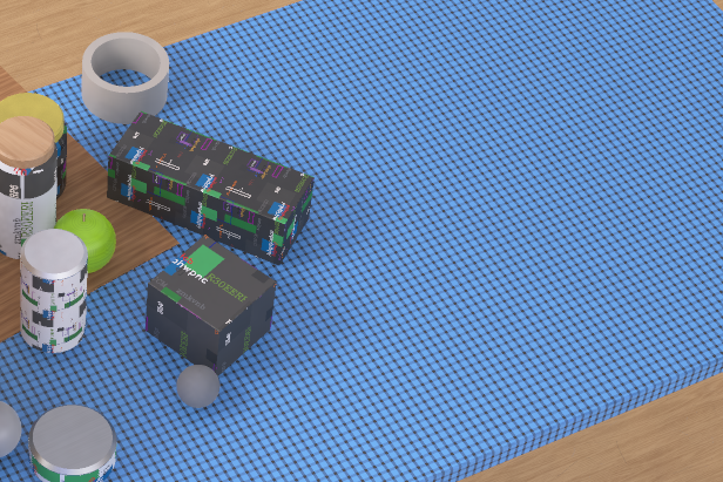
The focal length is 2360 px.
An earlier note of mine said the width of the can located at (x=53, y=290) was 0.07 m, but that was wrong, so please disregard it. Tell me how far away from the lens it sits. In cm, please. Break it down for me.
True span ≈ 6.4 cm
Endpoints: (20, 290), (86, 290)
Apparent span = 86 - 20 = 66 px
Distance from the camera = focal length × true span / apparent span = 2360 × 6.4 / 66 = 228.8 cm
